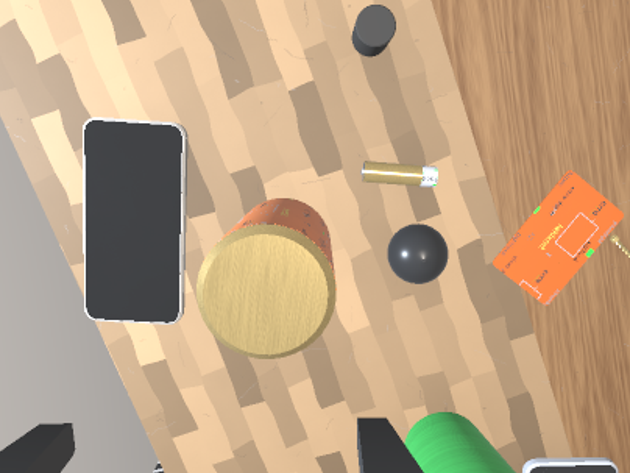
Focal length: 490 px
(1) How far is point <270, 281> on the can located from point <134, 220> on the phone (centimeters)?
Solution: 15.4 centimeters
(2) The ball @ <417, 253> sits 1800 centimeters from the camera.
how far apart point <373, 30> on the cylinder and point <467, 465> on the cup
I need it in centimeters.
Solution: 26.6 centimeters
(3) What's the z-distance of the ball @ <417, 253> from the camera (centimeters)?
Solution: 1800 centimeters can't be right. It looks like about 31 centimeters.
